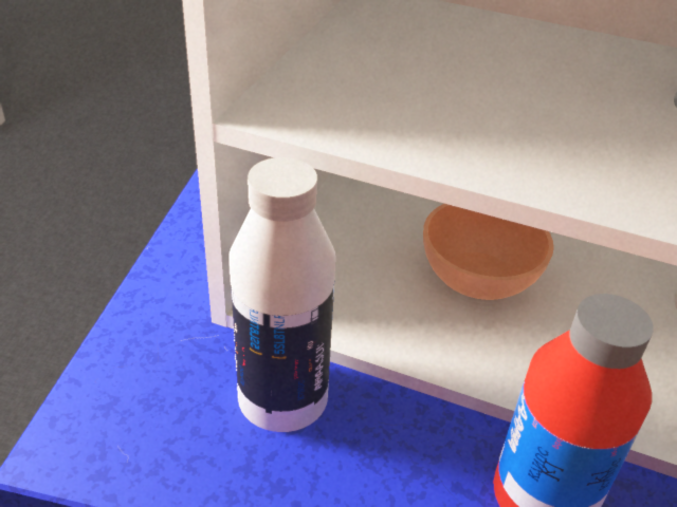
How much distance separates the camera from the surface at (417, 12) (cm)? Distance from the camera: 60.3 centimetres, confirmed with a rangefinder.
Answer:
60.3 cm
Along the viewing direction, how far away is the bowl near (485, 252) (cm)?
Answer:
63.1 cm
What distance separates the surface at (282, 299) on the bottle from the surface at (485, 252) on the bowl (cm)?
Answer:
25.6 cm
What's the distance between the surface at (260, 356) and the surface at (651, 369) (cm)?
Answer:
28.7 cm
